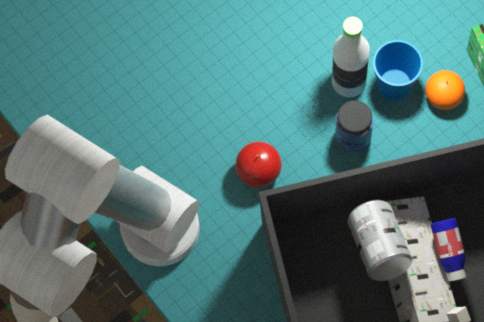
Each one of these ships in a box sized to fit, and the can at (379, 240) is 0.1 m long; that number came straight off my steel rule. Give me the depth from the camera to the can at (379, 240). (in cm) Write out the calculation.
Actual size ≈ 10.0 cm, as given
Edge pixels: (365, 203), (394, 277)
Size in the image = sqrt((394 - 365)^2 + (277 - 203)^2) = 79 px
Focal length ≈ 1480 px
Distance from the camera = focal length * actual size / size in the image = 1480 * 10.0 / 79 = 187.3 cm
